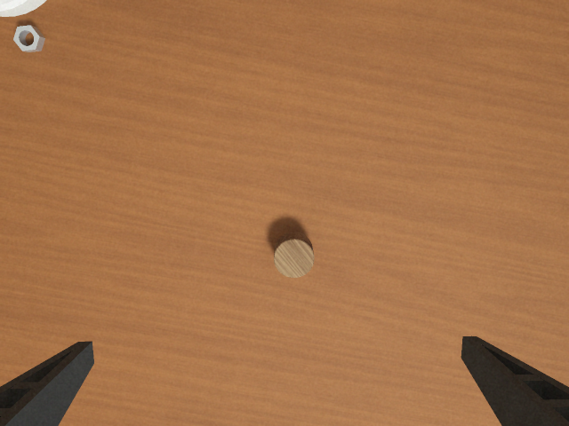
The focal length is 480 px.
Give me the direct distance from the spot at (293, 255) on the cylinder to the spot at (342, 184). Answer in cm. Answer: Roughly 6.5 centimeters.
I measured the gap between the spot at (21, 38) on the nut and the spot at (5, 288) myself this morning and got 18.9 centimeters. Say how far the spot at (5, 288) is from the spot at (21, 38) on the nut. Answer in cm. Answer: 18.9 centimeters.
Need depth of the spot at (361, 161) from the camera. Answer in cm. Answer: Roughly 35.6 centimeters.
